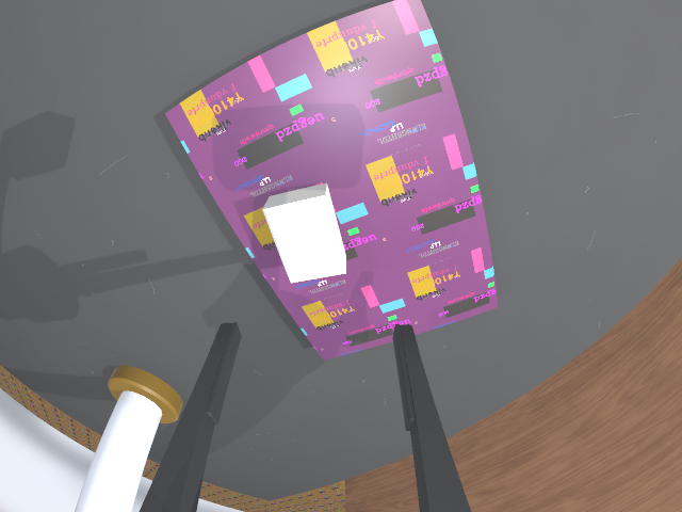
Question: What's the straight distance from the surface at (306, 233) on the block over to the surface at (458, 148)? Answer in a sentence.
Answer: Going straight from the surface at (306, 233) on the block to the surface at (458, 148) covers 84 millimetres.

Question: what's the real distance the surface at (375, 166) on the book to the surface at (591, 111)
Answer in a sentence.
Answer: The distance from the surface at (375, 166) on the book to the surface at (591, 111) is 140 millimetres.

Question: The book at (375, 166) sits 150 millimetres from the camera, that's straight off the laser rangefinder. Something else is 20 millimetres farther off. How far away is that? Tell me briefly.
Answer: That would be 170 millimetres.

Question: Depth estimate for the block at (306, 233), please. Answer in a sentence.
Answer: The camera sees the block at (306, 233) at a depth of 149 millimetres.

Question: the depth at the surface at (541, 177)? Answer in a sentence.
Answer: Along the camera's viewing axis, the surface at (541, 177) is 163 millimetres out.

